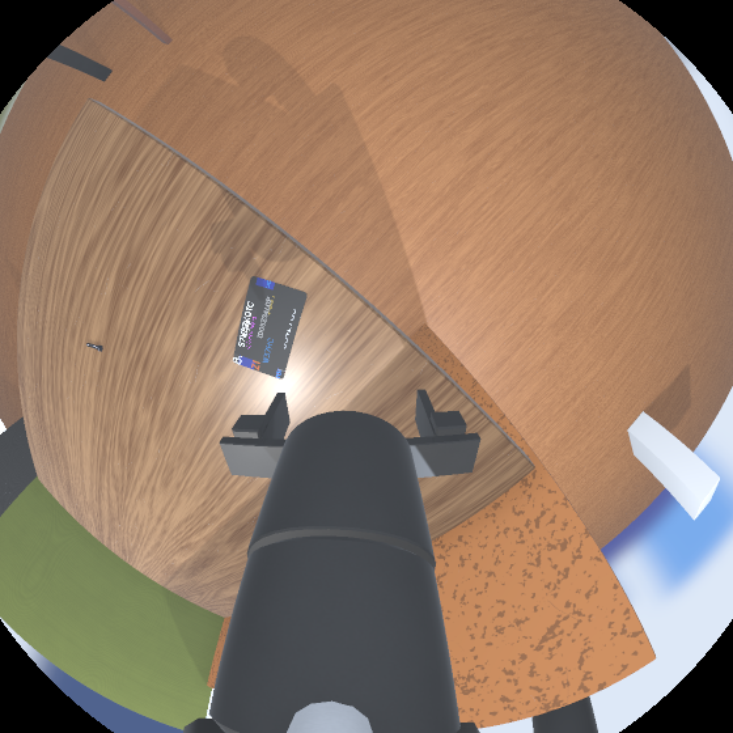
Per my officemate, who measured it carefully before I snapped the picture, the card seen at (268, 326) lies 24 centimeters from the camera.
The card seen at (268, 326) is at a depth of 24 centimeters.
